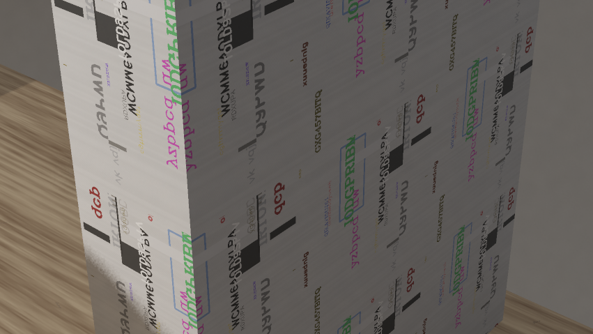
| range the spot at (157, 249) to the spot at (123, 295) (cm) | 3 |
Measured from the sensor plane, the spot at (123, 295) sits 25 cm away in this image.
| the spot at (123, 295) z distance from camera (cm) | 25 |
